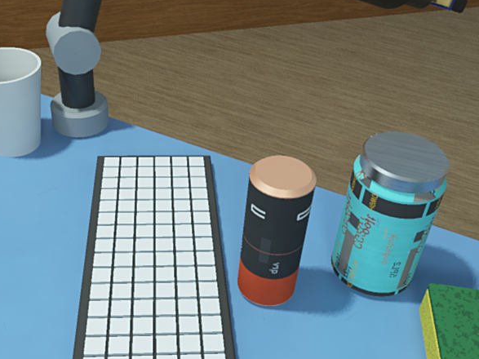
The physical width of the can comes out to 5.1 centimetres.
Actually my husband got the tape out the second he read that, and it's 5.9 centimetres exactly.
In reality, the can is 5.9 centimetres wide.
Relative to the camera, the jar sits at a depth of 56.9 centimetres.
